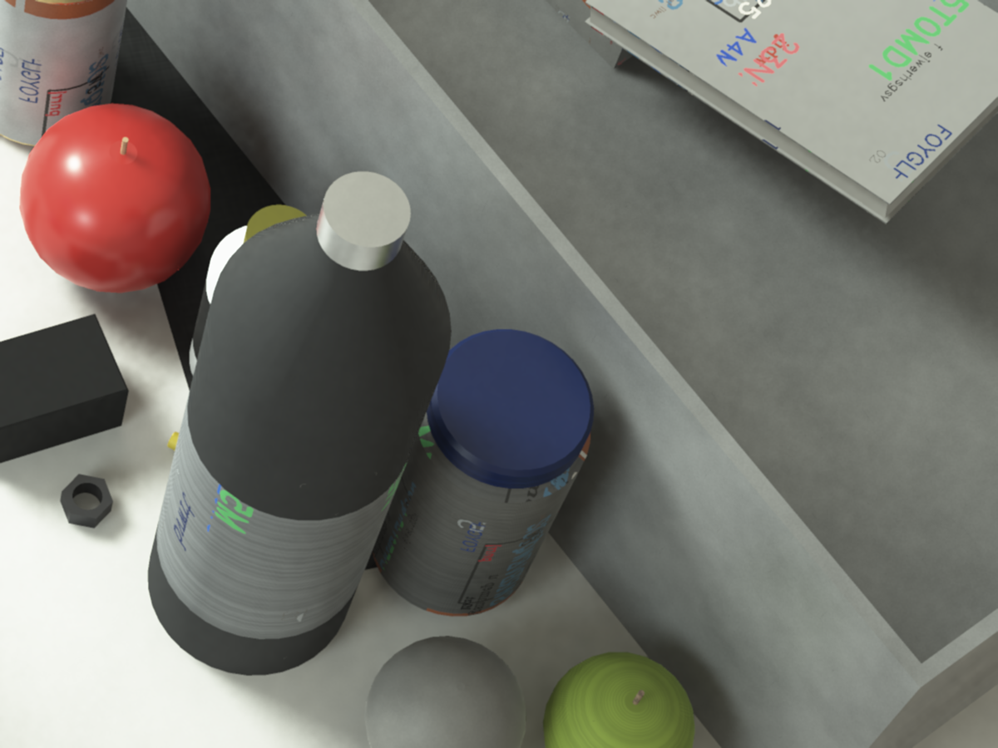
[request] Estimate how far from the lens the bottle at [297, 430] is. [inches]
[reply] 41.9 inches
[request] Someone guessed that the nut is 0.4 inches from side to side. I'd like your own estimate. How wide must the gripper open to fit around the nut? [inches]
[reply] 0.9 inches
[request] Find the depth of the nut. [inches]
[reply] 50.5 inches
